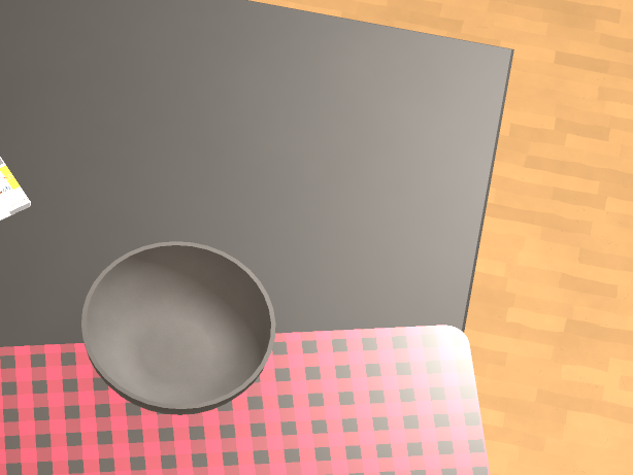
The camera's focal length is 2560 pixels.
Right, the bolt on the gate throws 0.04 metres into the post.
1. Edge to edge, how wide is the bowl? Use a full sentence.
The physical width of the bowl comes out to 0.13 metres.
